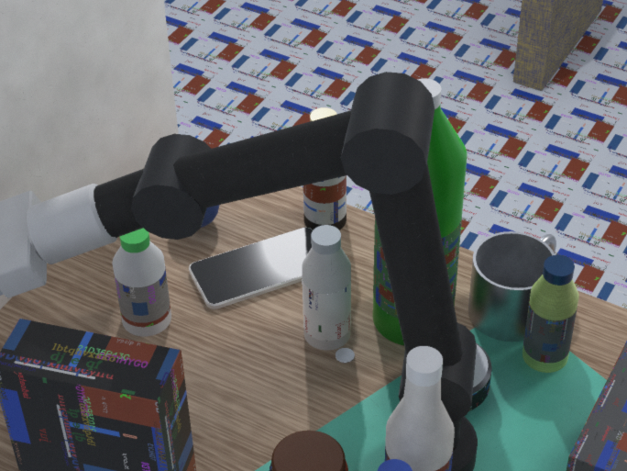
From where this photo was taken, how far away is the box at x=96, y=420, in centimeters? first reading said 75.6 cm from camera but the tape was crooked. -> 115.7 cm
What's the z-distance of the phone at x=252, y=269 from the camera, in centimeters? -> 149.7 cm
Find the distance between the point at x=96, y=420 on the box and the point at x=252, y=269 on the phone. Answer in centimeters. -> 38.1 cm
